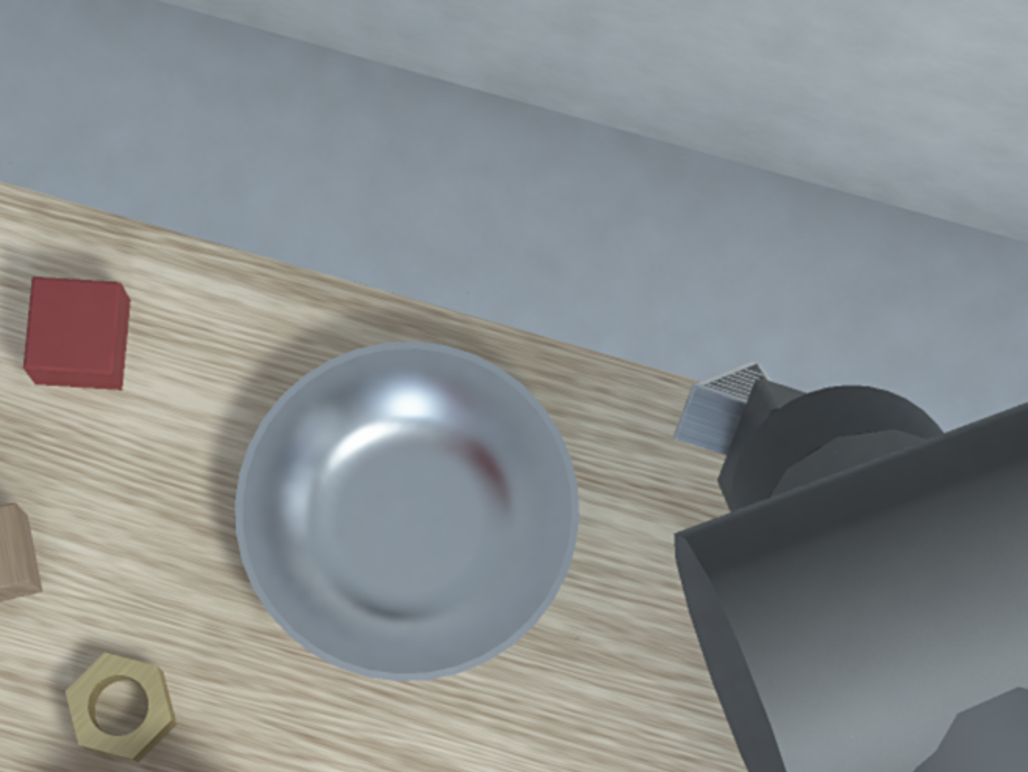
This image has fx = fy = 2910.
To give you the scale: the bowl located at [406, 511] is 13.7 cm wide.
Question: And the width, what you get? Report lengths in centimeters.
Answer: 13.7 cm

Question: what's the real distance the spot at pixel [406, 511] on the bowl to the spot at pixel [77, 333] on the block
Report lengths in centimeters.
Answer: 15.3 cm

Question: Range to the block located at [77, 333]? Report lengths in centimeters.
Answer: 118 cm

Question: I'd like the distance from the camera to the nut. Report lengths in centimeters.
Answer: 116.7 cm

